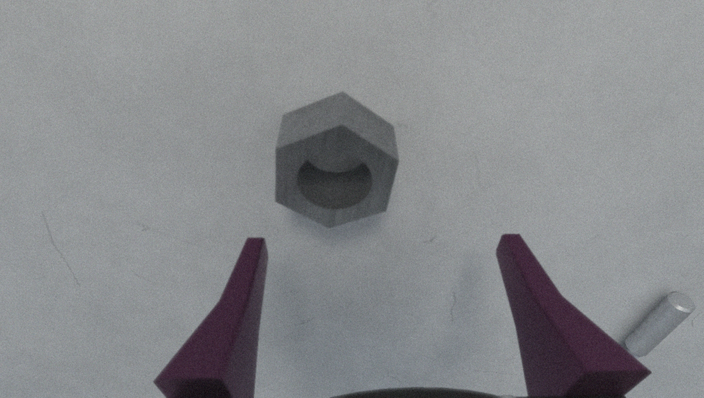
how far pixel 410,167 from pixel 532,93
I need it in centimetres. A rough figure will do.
It comes to 4 centimeters.
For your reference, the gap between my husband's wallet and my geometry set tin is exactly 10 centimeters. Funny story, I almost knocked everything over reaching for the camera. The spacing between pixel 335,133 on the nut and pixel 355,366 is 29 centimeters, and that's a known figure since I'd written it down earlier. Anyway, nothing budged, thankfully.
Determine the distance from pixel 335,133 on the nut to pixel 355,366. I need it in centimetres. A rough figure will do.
I'll go with the given 29 centimeters.
